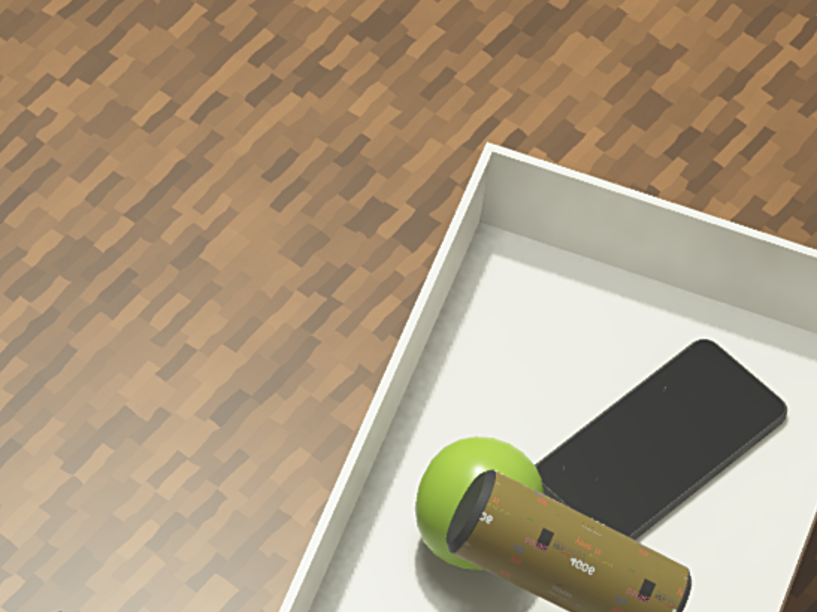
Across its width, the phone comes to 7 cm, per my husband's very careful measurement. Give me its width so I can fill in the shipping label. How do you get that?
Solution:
Real size = 7.0 cm, as given
There's nothing to calculate: the width is 7.0 cm.
